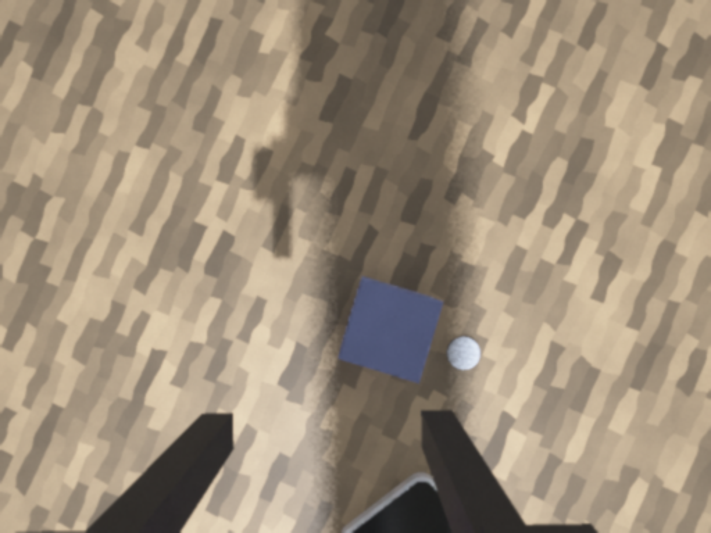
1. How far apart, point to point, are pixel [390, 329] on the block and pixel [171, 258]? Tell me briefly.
6 inches or so.
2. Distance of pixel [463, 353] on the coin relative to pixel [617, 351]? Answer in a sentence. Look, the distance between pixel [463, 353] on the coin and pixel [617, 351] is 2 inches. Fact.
I get 2 inches.
